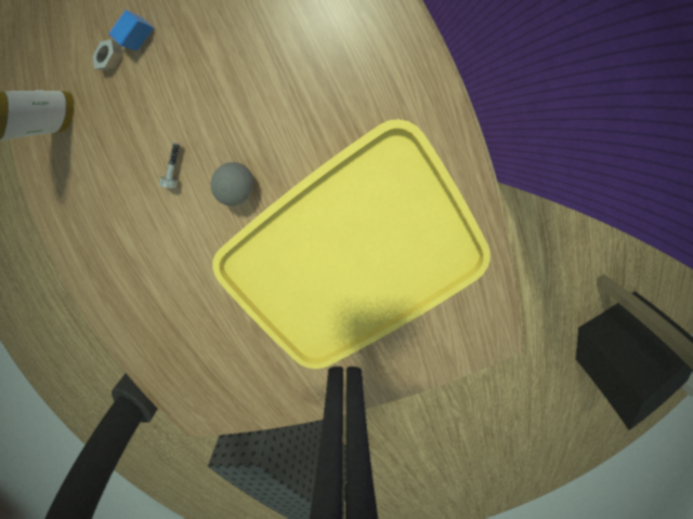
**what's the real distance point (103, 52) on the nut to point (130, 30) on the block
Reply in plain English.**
Roughly 2.6in in a straight line.

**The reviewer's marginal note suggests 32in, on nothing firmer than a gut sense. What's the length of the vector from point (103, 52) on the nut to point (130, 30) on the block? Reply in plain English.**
I get 2.6in.

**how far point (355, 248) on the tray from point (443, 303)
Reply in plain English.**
Roughly 4.4in.

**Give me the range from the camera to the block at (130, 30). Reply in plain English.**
I'd say 6.3in.

